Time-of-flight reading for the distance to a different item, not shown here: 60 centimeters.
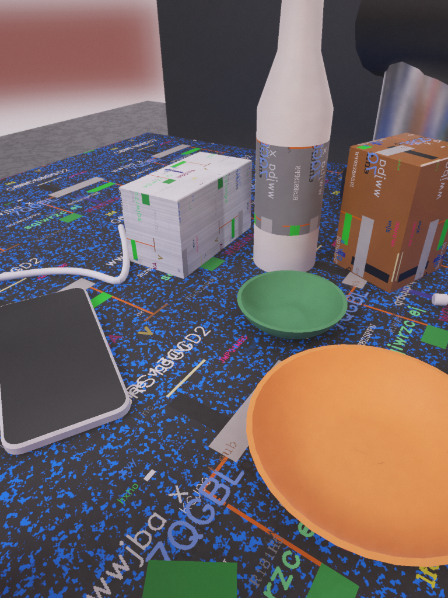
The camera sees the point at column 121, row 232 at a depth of 46 centimeters.
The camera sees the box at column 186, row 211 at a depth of 36 centimeters.
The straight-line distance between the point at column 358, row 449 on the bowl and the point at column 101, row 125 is 510 centimeters.
